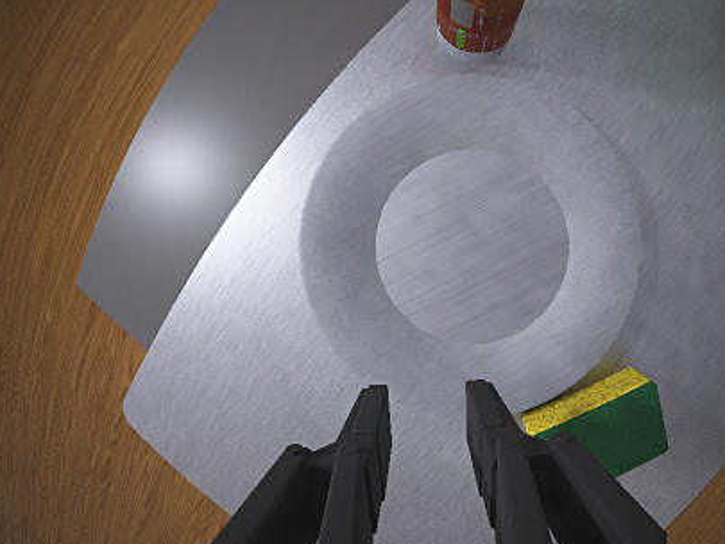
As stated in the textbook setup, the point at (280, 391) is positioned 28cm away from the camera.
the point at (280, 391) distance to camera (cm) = 28
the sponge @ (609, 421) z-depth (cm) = 20.7
